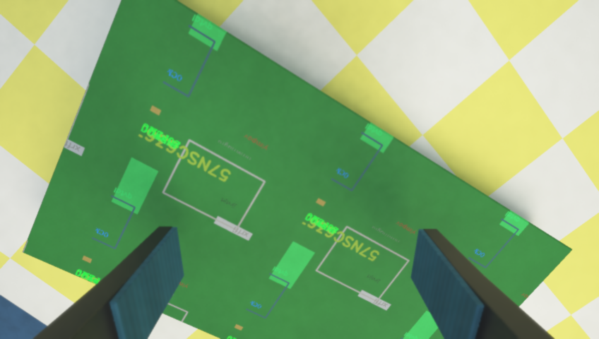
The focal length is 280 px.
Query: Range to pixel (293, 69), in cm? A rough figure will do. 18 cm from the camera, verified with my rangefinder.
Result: 18 cm
